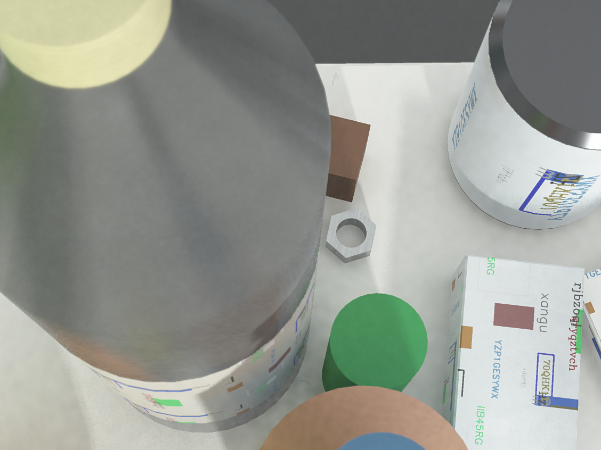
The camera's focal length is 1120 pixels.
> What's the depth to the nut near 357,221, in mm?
about 474 millimeters
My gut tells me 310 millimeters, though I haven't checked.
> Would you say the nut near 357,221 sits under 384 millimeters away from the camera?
no
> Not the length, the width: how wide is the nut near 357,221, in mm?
about 19 millimeters
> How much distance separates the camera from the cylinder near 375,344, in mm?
about 382 millimeters
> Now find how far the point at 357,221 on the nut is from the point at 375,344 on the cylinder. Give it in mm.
about 101 millimeters
